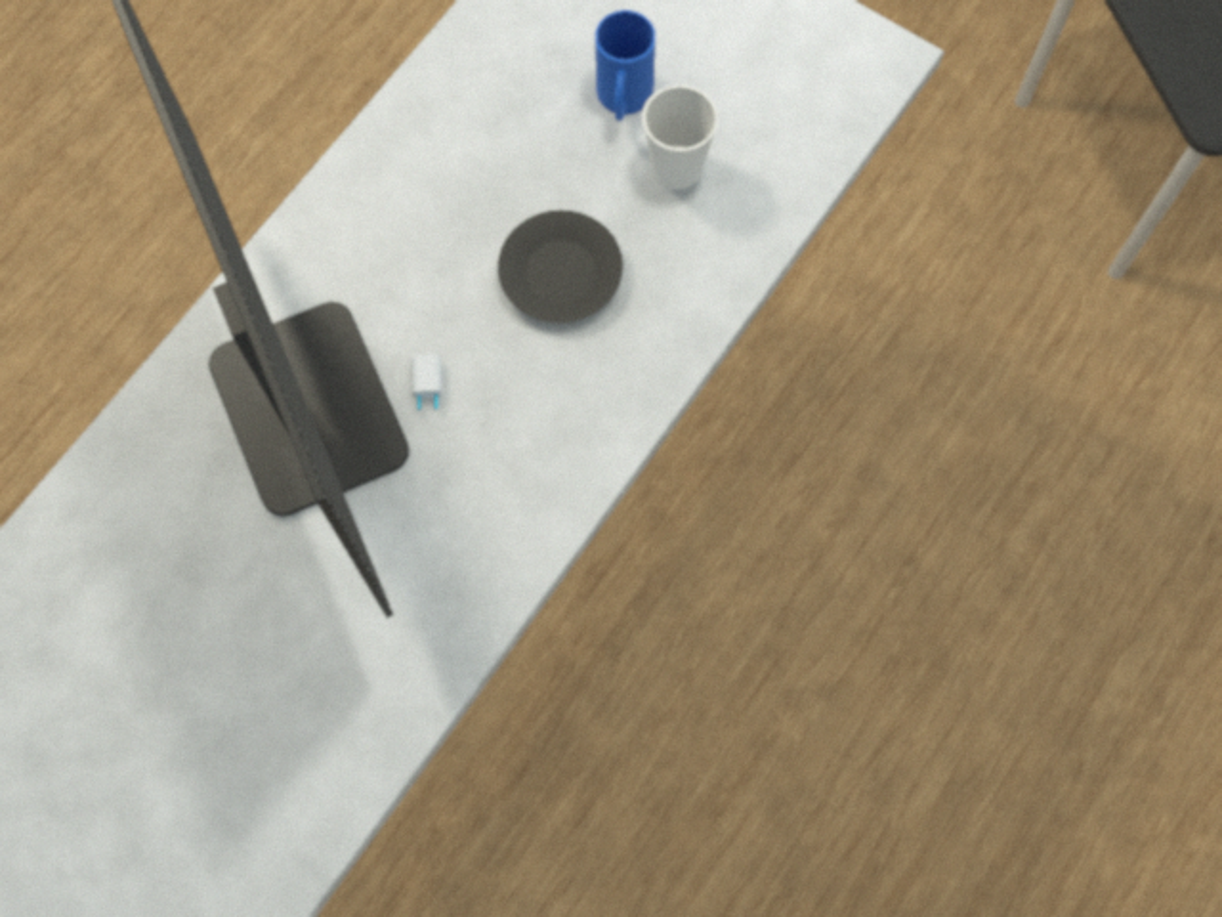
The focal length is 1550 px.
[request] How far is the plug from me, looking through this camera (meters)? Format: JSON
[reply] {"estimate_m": 1.71}
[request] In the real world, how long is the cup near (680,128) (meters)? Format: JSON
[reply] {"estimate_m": 0.12}
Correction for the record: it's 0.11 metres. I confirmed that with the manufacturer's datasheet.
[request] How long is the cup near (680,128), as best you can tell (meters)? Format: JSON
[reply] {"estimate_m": 0.11}
